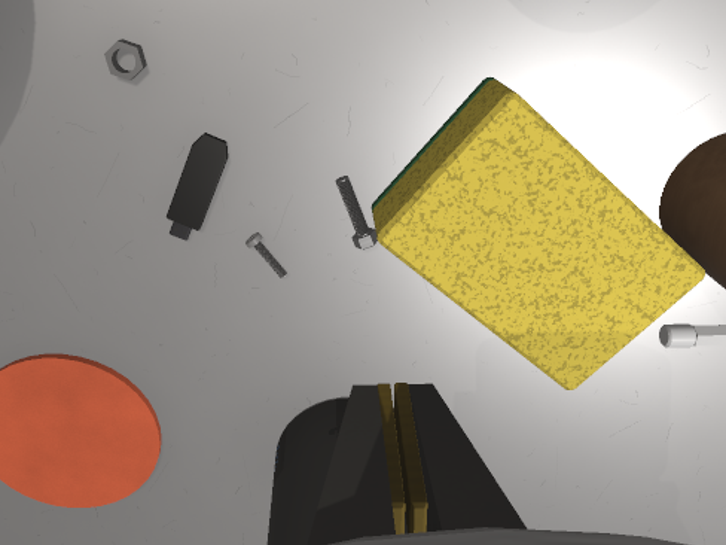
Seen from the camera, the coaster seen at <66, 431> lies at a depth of 0.319 m.
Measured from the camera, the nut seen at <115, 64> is 0.249 m away.
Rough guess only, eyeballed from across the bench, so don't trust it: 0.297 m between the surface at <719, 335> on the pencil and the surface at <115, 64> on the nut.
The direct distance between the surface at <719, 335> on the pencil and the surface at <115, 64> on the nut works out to 0.285 m.
